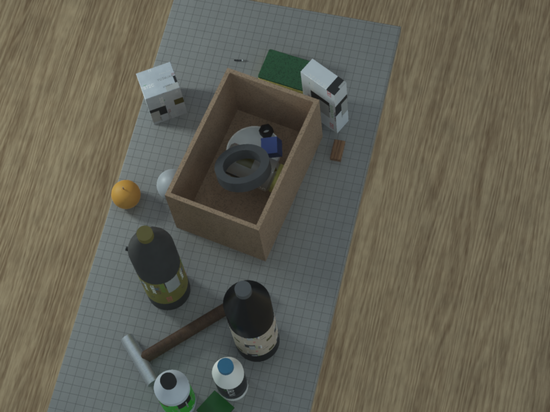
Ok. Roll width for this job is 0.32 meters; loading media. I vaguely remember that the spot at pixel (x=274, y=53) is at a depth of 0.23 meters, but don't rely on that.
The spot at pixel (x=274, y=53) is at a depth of 3.01 meters.
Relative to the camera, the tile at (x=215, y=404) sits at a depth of 2.75 meters.
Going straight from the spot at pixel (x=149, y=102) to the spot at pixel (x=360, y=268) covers 1.03 meters.
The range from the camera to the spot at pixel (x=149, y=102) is 2.9 meters.
